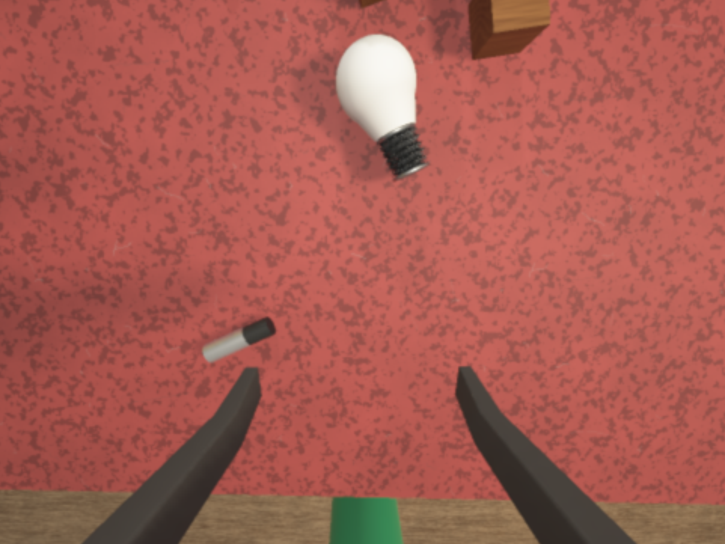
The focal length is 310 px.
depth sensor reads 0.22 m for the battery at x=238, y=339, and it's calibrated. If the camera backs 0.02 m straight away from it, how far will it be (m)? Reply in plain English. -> It works out to 0.24 m.
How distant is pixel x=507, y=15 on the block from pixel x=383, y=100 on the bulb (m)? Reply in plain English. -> 0.08 m
